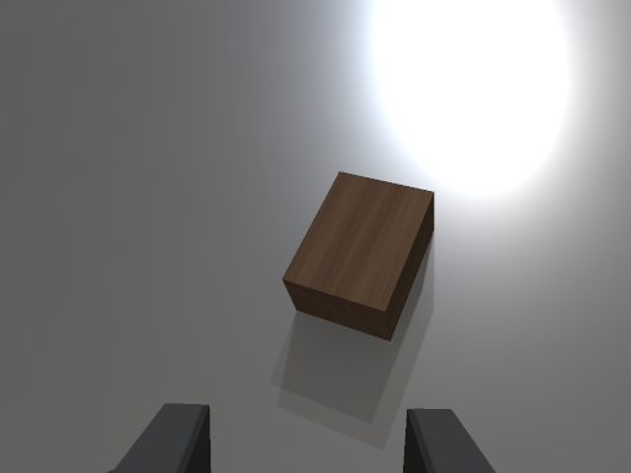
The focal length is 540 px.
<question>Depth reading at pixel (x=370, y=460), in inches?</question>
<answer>5.5</answer>
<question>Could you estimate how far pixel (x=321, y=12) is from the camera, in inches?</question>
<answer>10.2</answer>
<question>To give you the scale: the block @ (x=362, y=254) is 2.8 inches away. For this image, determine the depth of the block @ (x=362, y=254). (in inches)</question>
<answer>2.8</answer>
